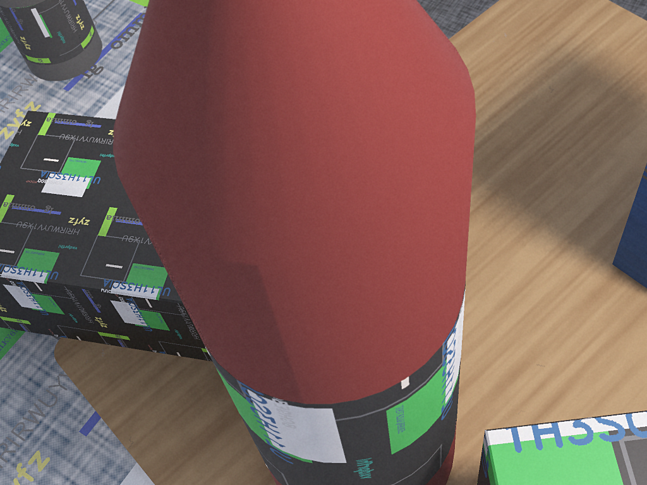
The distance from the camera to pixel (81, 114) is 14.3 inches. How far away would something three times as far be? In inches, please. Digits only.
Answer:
42.9
